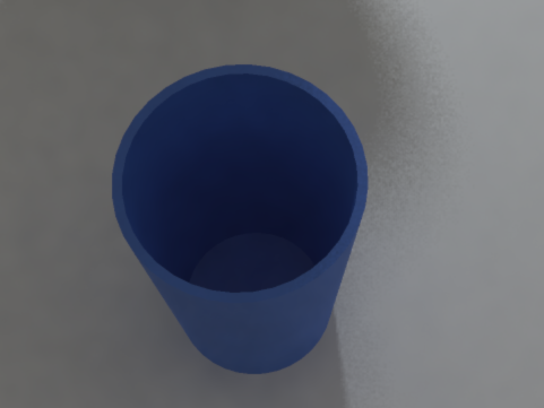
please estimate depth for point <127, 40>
roughly 71.3 cm
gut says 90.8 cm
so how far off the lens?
roughly 71.3 cm
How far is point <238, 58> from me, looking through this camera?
roughly 70.9 cm
